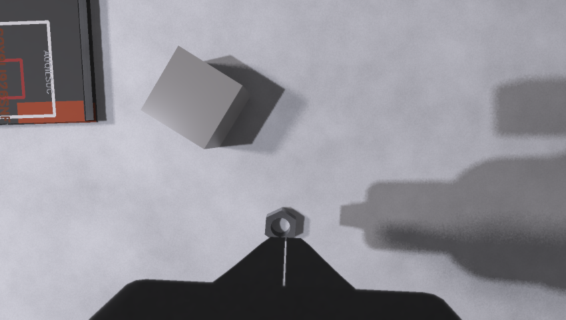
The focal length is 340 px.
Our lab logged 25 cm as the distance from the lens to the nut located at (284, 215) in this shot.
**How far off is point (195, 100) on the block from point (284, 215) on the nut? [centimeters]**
10.3 cm

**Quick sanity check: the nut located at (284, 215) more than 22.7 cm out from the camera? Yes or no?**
Yes

